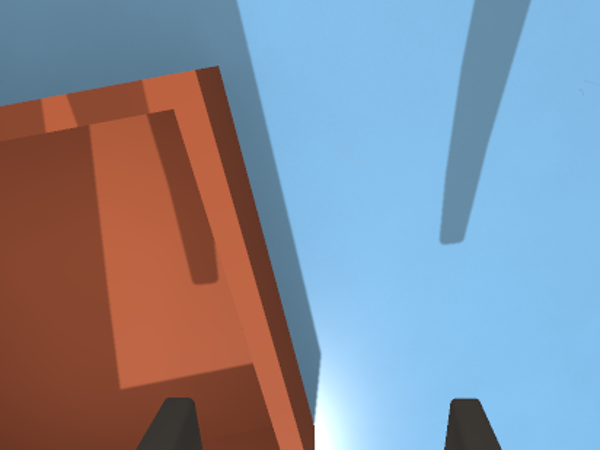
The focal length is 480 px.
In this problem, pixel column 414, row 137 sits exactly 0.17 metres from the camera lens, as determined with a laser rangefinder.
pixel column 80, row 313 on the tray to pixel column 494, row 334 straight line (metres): 0.17
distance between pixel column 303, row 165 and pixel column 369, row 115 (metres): 0.03
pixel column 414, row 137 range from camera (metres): 0.17
